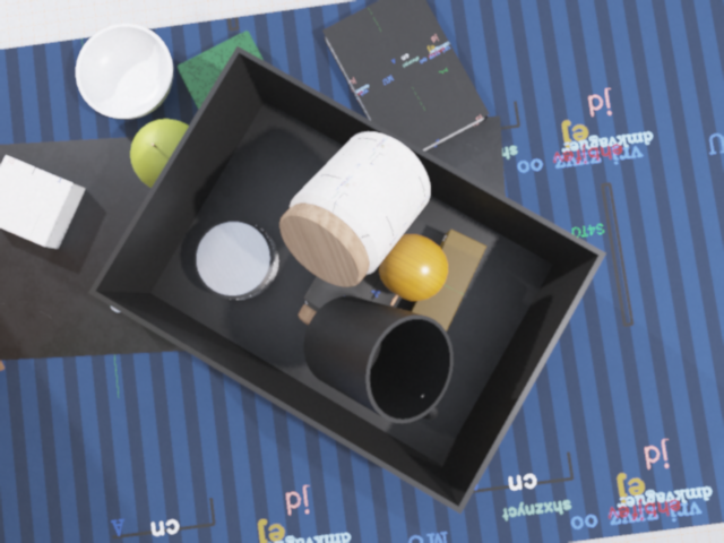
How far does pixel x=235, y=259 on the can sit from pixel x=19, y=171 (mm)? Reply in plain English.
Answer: They're about 259 mm apart.
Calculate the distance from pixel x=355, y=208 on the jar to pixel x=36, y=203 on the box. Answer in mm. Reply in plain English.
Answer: 389 mm
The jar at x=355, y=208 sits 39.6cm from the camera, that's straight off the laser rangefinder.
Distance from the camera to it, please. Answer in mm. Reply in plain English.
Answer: You said it's 396 mm.
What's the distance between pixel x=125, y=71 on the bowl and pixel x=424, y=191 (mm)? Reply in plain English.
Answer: Straight line: 393 mm.
